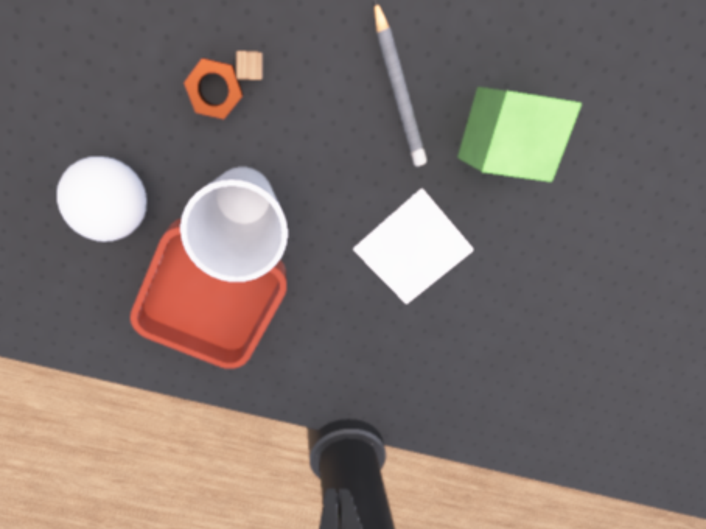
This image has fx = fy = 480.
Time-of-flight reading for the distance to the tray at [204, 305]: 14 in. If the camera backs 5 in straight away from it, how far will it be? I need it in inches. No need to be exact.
19 in.
